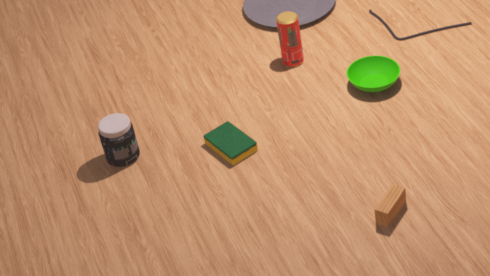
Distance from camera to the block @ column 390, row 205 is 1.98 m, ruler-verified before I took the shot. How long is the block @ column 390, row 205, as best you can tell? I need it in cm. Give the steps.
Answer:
Depth ≈ 198.0 cm (from the question)
Edges: (378, 224), (402, 187)
Span in the image = √((402 − 378)² + (224 − 187)²) = 44 px
Focal length ≈ 990 px
Real span = depth × span in the image / focal length = 198.0 × 44 / 990 = 8.8 cm
